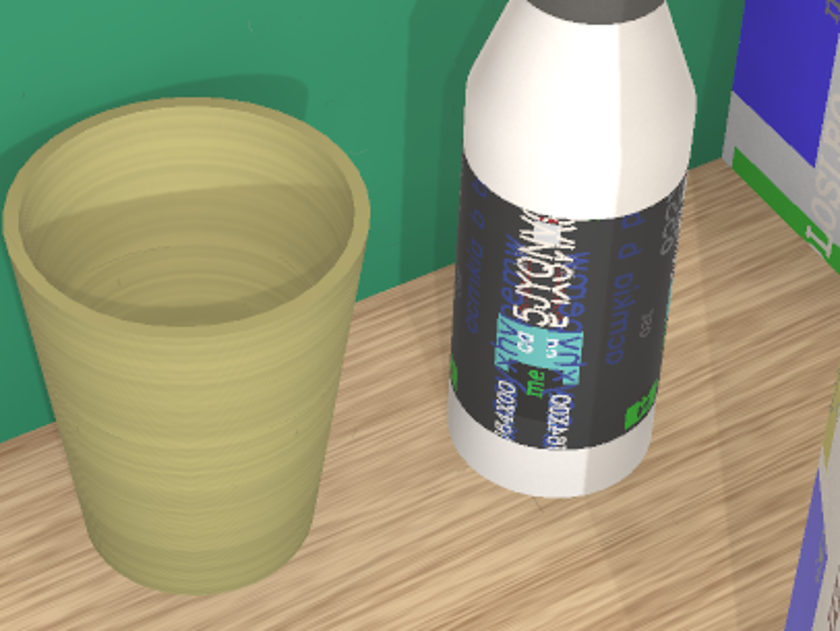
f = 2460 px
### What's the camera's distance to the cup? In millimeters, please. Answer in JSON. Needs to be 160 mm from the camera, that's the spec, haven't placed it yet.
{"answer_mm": 459}

